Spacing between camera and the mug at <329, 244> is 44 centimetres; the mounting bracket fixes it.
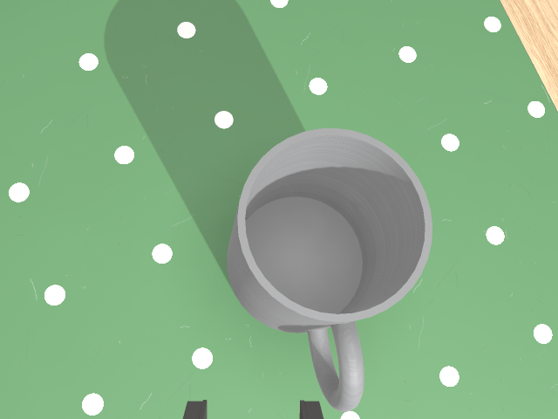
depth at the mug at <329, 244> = 44 centimetres.
